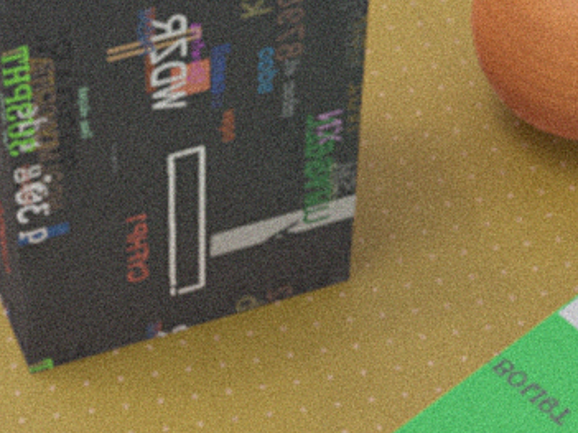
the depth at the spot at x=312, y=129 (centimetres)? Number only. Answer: 56.2
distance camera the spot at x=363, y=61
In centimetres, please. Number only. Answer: 55.1
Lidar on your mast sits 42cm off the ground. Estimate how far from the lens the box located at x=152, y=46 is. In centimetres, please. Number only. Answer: 52
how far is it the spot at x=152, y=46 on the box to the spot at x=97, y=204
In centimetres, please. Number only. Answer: 4.9
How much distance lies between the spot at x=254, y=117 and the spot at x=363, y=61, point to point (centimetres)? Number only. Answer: 2.9
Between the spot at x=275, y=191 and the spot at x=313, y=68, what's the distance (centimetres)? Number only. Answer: 4.1
